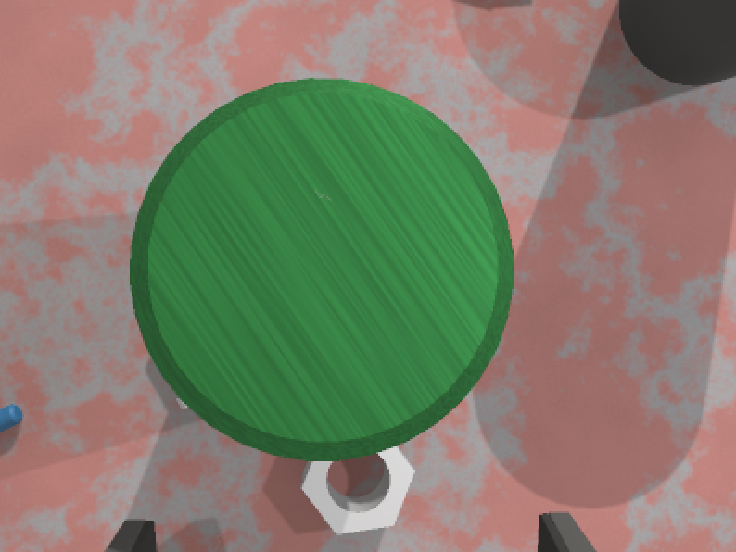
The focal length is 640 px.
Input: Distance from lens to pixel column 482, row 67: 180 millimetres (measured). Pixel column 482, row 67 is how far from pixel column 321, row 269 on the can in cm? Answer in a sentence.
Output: As the crow flies, pixel column 321, row 269 on the can to pixel column 482, row 67 is 12.1 cm.
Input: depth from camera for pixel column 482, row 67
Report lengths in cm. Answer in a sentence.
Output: Pixel column 482, row 67 has a depth from the camera of 18 cm.
